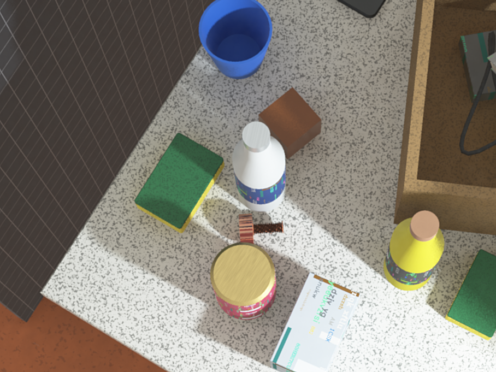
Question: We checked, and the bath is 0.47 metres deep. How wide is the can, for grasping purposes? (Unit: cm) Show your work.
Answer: Depth ≈ 158.1 cm
Edges: (211, 283), (275, 278)
Apparent span = √((275 - 211)² + (283 - 278)²) = 64 px
Focal length ≈ 1390 px
Real span = depth × apparent span / focal length = 158.1 × 64 / 1390 = 7.3 cm
